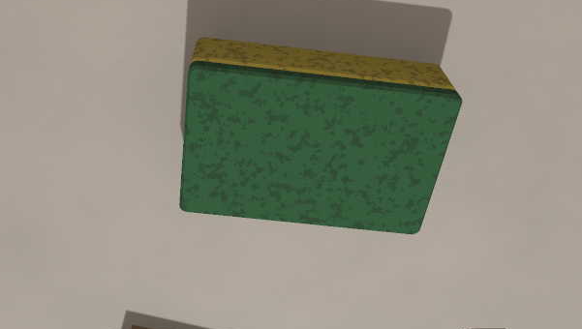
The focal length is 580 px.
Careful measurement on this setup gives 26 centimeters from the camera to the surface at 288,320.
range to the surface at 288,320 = 26 centimeters
